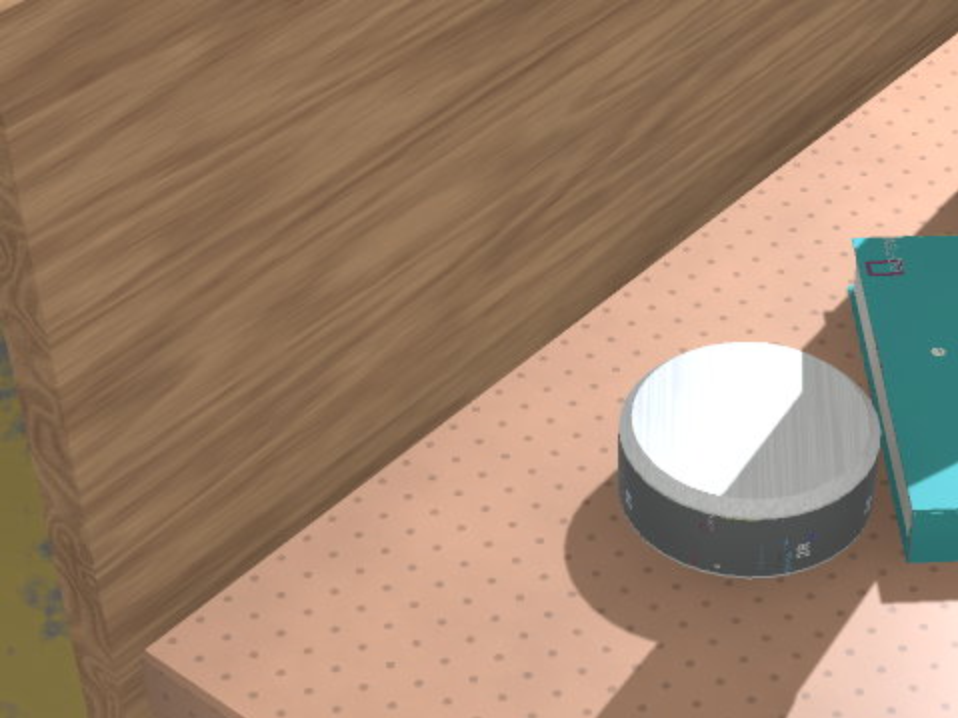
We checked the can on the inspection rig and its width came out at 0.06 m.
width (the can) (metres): 0.06
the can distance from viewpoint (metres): 0.541
